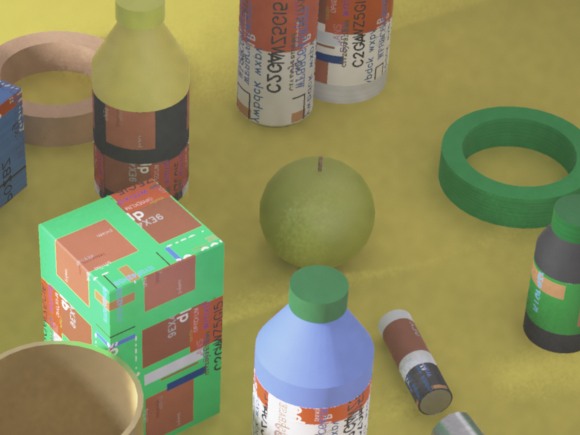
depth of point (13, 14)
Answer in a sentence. I'd estimate 138.2 cm.
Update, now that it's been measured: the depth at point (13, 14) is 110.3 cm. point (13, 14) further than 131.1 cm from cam Nope.
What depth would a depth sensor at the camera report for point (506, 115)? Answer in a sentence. The camera is 101.1 cm from point (506, 115).
